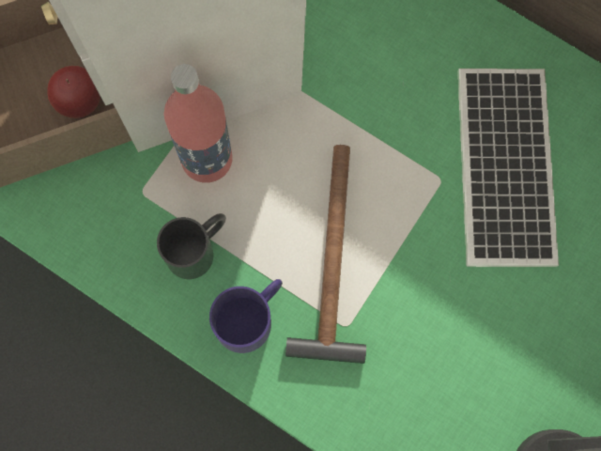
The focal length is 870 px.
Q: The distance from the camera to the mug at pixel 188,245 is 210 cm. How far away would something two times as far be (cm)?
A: 420 cm
